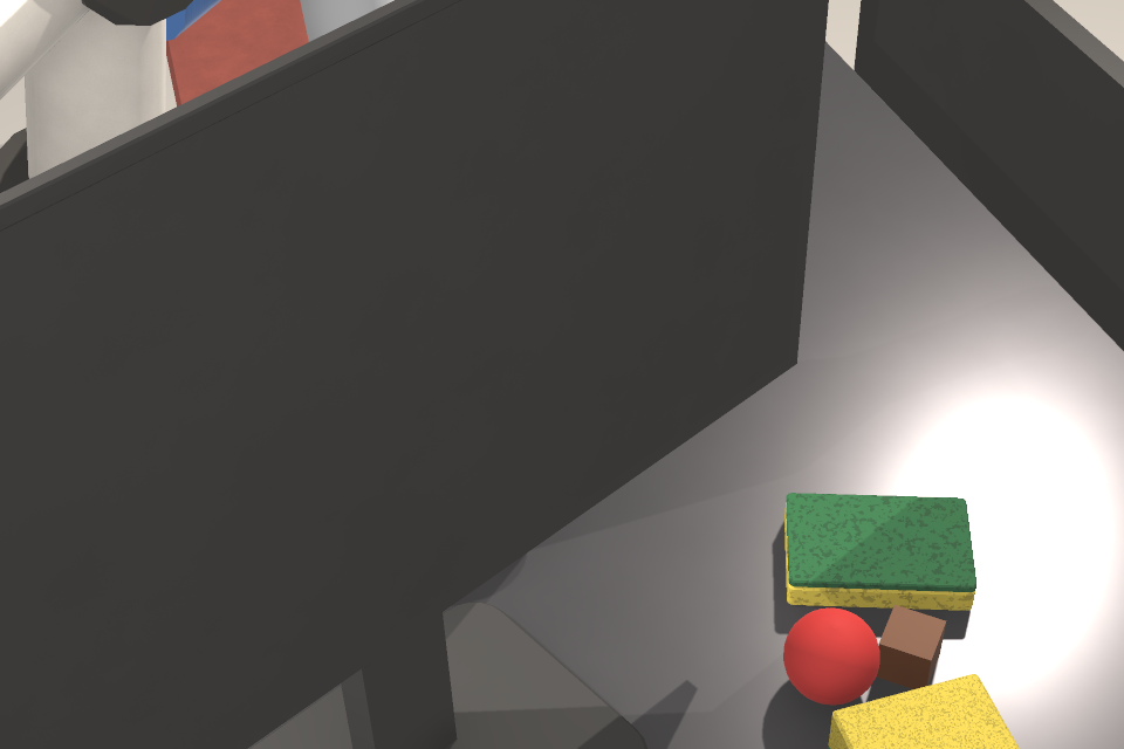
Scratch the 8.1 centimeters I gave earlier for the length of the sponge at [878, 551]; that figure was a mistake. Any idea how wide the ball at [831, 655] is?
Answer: 5.5 centimeters
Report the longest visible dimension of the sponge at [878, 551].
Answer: 11.5 centimeters
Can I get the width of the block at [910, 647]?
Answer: 3.5 centimeters
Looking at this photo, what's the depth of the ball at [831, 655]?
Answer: 105.2 centimeters
